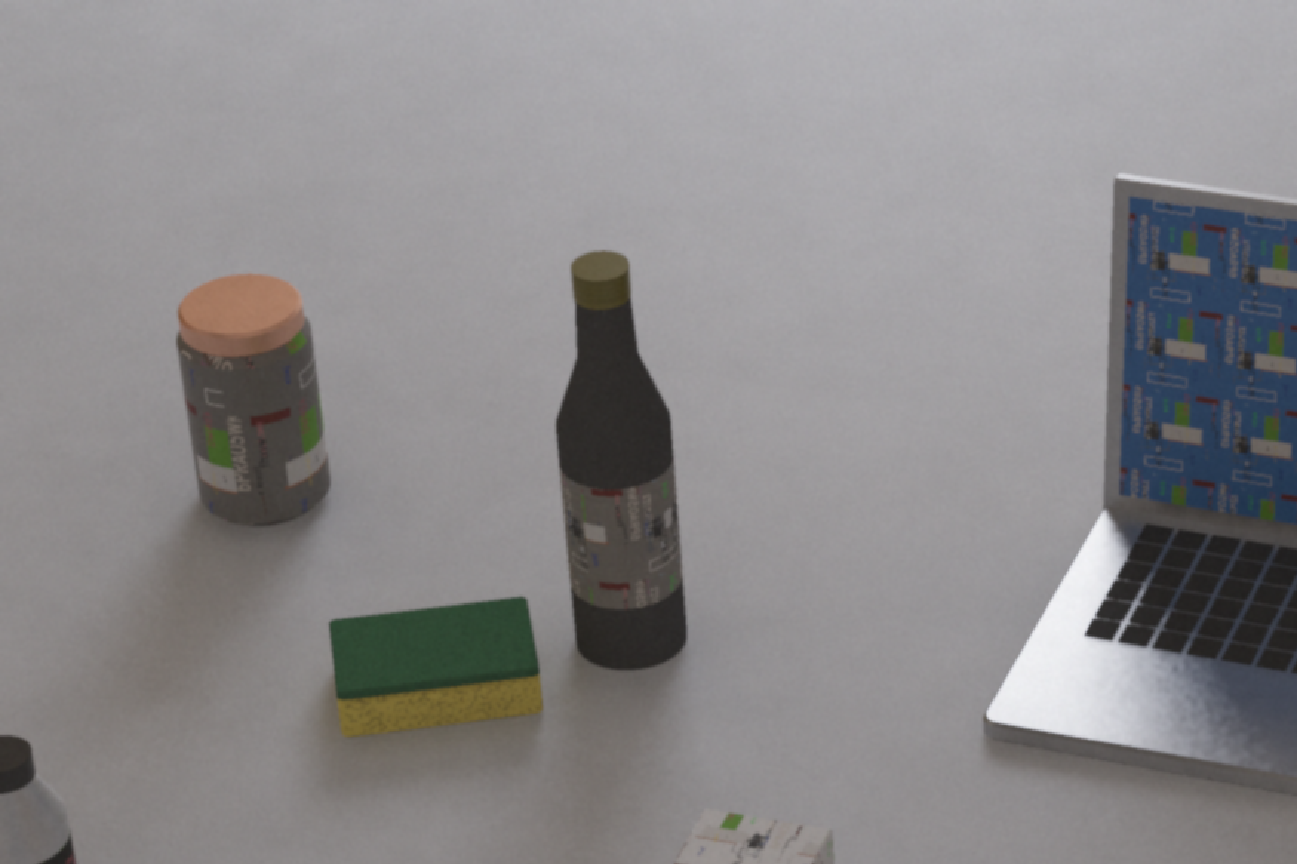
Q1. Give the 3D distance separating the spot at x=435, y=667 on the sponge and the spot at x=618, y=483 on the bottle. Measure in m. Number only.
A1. 0.14

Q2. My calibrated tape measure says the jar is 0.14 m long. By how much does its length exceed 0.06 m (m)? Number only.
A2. 0.08

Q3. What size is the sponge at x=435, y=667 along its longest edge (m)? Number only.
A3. 0.1

